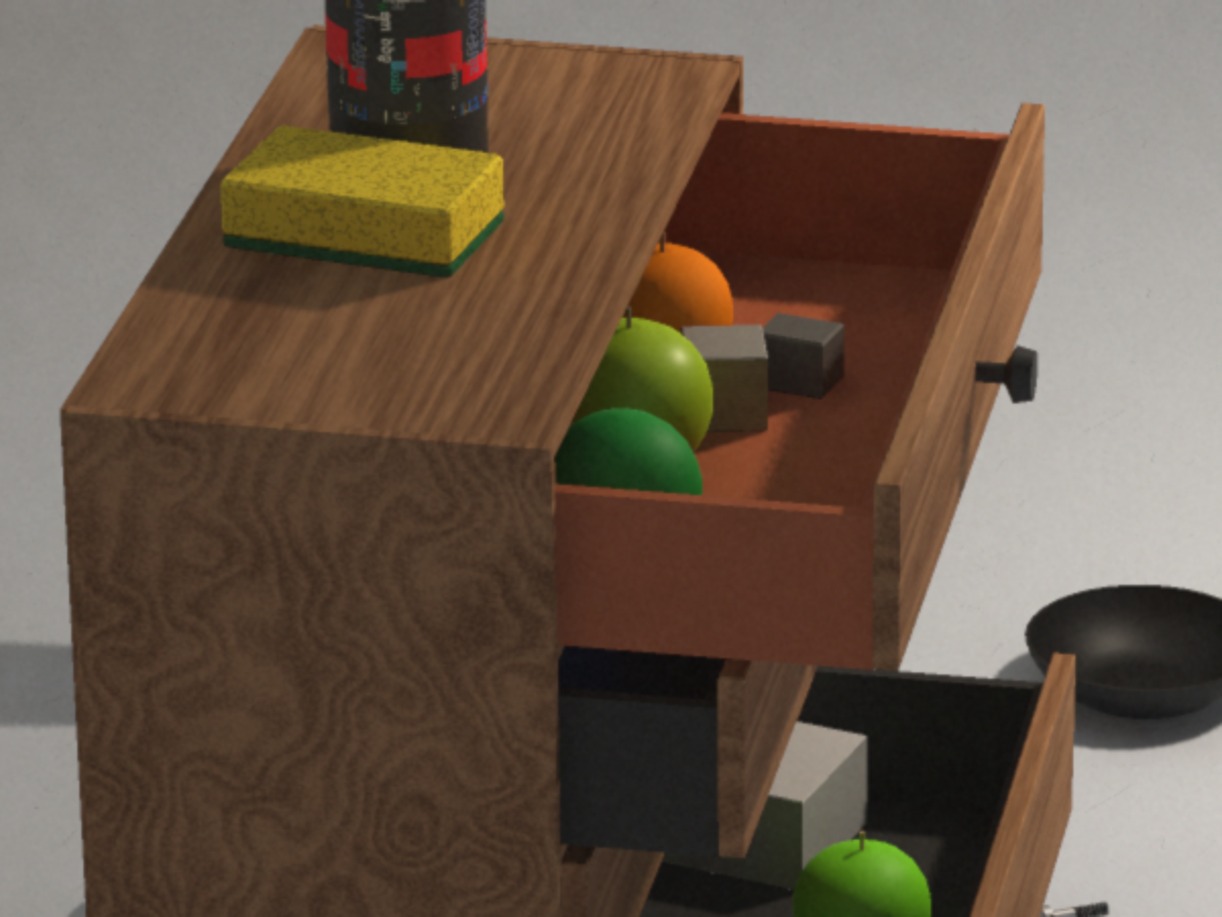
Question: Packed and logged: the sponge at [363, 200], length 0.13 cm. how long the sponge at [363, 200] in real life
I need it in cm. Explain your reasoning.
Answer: 0.13 cm can't be right, so I'll go by the picture.
Distance from the camera ≈ 329.5 cm
Endpoints: (220, 182), (501, 220)
Size in the image = √((501 - 220)² + (220 - 182)²) = 284 px
Focal length ≈ 7030 px
Physical size = distance from the camera × size in the image / focal length = 329.5 × 284 / 7030 = 13.3 cm
